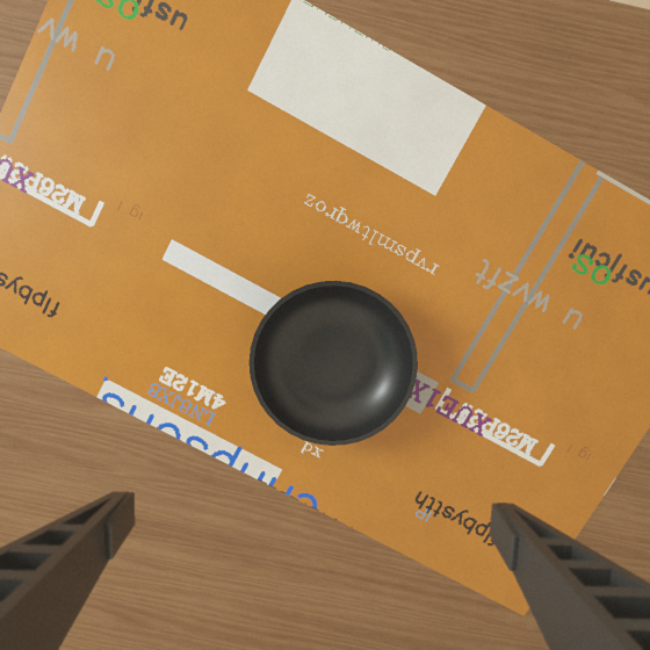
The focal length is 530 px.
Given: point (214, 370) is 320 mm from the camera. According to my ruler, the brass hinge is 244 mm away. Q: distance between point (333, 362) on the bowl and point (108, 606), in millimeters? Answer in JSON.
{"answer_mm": 220}
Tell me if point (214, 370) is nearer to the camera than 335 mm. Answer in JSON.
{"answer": true}
